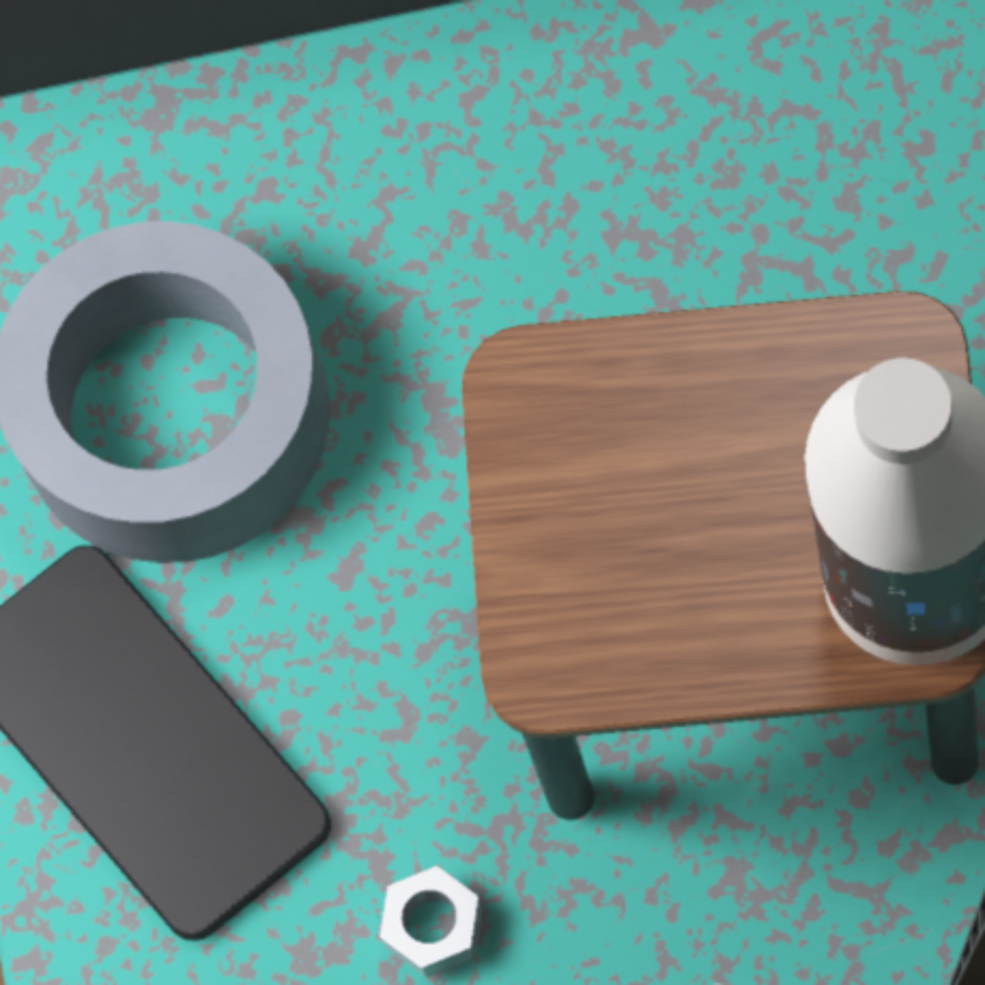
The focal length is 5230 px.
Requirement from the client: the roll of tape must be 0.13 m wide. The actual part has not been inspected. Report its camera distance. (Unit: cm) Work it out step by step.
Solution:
Physical span: about 11.3 cm
Opposite edges: (28, 472), (299, 309)
Apparent span = sqrt((299 - 28)^2 + (472 - 309)^2) = 316 px
Depth = focal length * physical span / apparent span = 5230 * 11.3 / 316 = 187.0 cm
